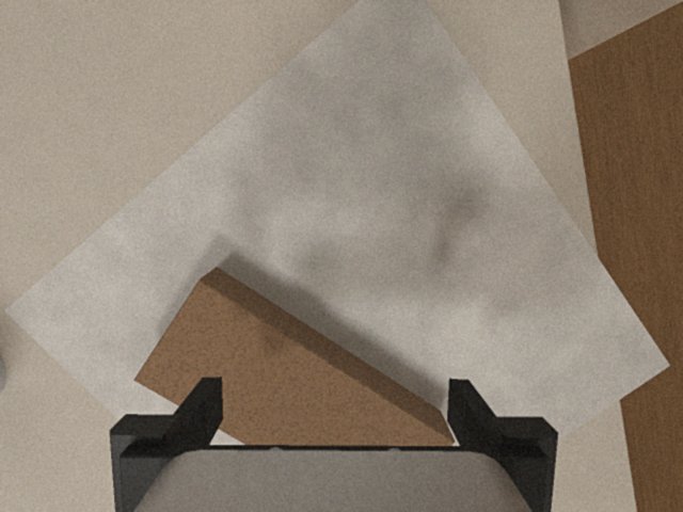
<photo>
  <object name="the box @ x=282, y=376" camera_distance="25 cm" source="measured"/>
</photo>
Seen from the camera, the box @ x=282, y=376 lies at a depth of 25 cm.
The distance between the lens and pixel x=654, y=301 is 132.6 cm.
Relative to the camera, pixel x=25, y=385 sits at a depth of 28.8 cm.
